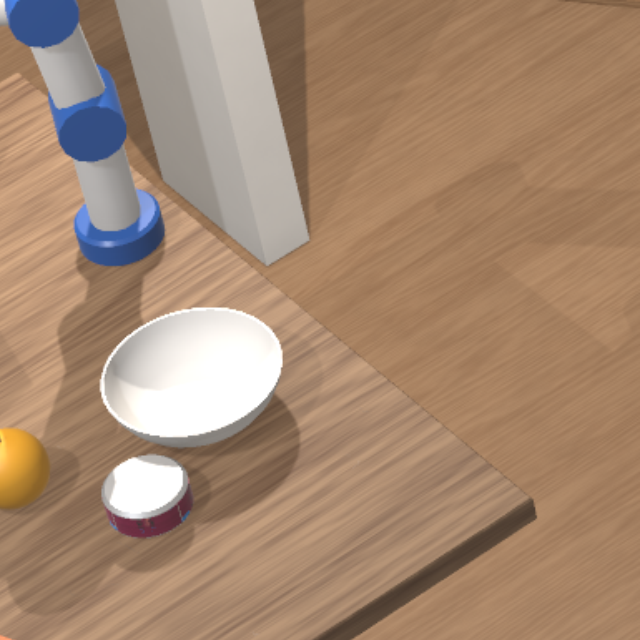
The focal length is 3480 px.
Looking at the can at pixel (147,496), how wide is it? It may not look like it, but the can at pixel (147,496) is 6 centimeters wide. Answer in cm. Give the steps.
Real size = 6.0 cm (from the question)
Answer: 6.0 cm
